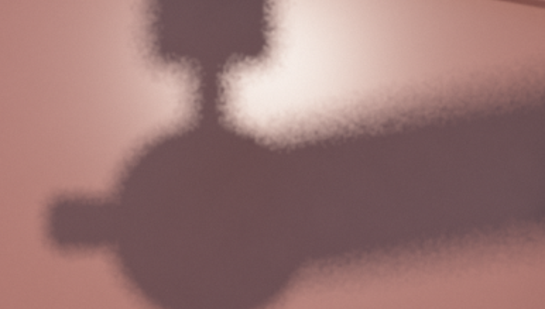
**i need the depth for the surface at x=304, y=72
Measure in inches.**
About 10.8 inches

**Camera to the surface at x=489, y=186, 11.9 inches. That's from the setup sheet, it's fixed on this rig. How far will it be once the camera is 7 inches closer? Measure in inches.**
4.9 inches

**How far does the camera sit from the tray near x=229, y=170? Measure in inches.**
About 11.7 inches

